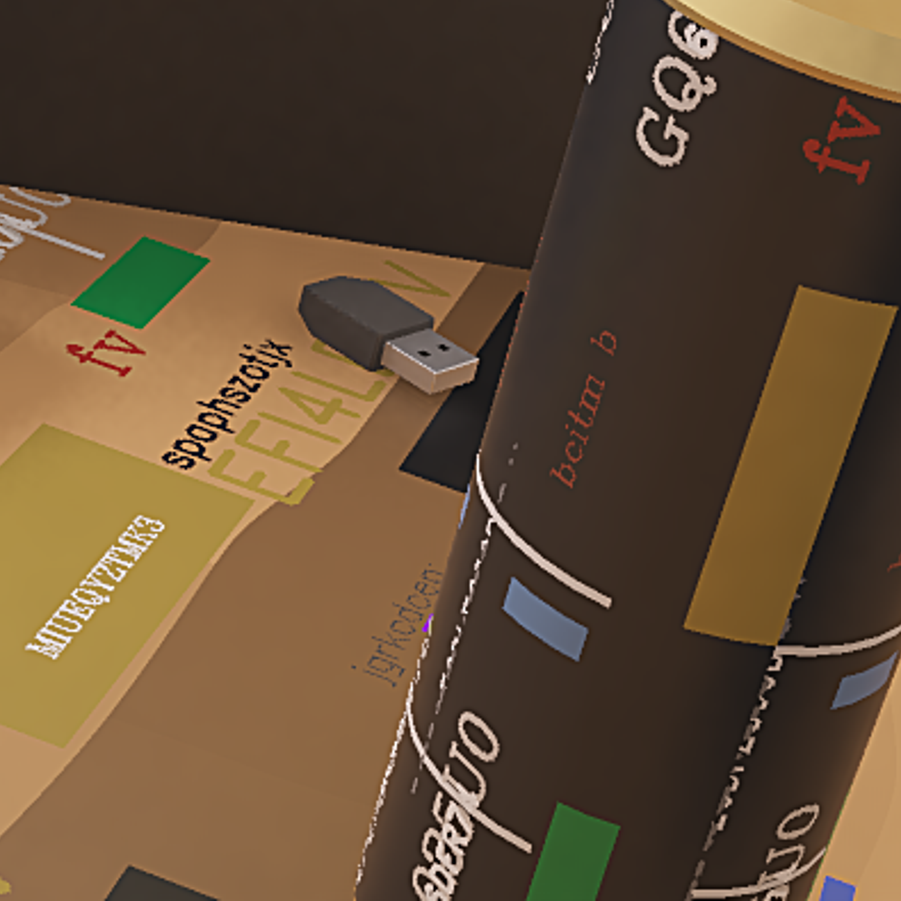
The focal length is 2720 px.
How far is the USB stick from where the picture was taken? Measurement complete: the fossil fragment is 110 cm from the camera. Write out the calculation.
Real span ≈ 3.4 cm
Opposite edges: (304, 285), (464, 382)
Apparent span = √((464 − 304)² + (382 − 285)²) = 187 px
Depth = focal length × real span ÷ apparent span = 2720 × 3.4 ÷ 187 = 49.5 cm
